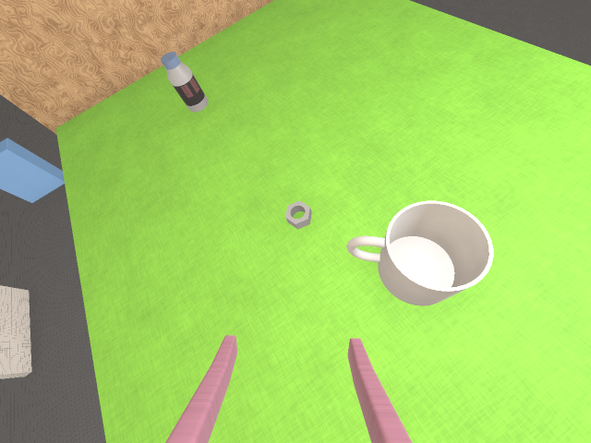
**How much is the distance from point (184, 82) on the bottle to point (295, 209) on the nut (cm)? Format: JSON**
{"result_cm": 33.5}

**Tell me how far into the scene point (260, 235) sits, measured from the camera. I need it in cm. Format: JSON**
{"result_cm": 35.4}

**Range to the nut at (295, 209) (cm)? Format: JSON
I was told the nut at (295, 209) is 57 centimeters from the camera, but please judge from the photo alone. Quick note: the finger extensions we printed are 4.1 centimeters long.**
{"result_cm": 35.3}

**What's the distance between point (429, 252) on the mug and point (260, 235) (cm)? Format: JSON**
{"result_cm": 21.8}

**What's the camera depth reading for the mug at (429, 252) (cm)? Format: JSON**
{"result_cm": 29.3}

